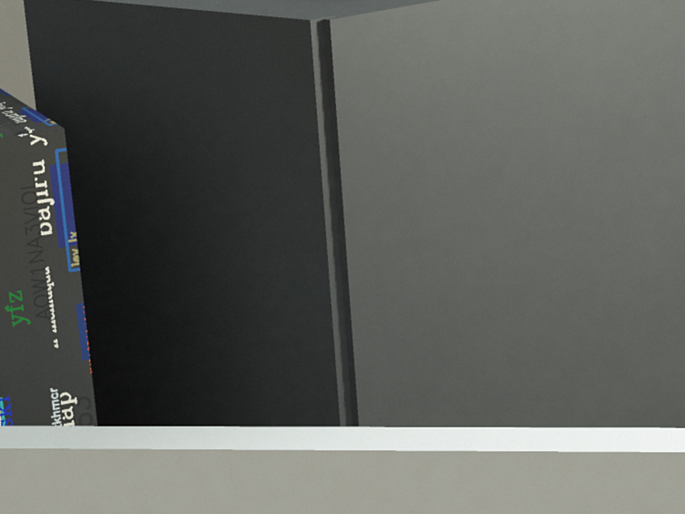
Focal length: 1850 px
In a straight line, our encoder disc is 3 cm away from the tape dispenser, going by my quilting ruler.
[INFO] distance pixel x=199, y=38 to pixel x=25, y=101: 347 cm
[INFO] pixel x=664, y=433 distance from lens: 56 cm
